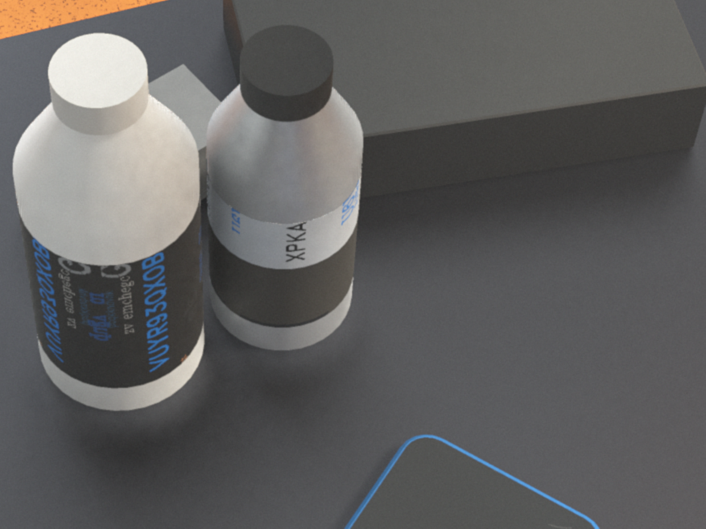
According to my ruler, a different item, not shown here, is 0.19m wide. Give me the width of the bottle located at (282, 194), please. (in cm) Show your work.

Depth ~ 67.5 cm
Endpoints: (207, 187), (359, 187)
Size in the image = 359 - 207 = 152 px
Focal length ~ 2000 px
True size = depth * size in the image / focal length = 67.5 * 152 / 2000 = 5.1 cm
